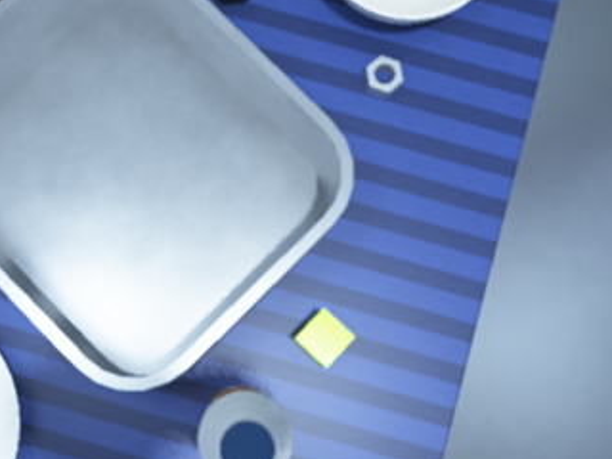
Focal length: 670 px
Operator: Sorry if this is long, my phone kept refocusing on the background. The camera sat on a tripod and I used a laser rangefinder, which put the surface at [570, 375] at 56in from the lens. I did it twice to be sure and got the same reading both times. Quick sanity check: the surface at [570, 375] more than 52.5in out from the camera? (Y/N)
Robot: Y
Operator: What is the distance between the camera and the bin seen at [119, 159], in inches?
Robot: approximately 23.1in
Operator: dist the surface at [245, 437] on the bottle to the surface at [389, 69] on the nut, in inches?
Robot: approximately 14.4in
